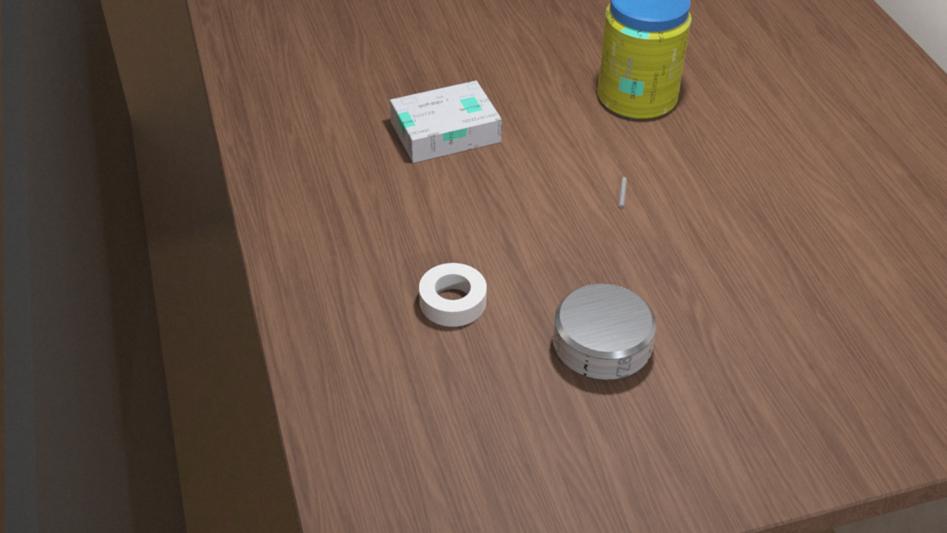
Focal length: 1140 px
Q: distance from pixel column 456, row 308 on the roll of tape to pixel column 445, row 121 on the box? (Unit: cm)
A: 24.5 cm
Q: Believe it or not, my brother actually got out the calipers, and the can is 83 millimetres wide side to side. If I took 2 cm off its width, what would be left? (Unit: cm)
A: 6.3 cm
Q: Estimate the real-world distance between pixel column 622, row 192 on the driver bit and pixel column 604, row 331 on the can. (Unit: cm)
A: 21.5 cm
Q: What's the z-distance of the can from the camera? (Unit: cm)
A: 94.2 cm
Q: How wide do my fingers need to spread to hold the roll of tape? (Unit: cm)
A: 5.8 cm
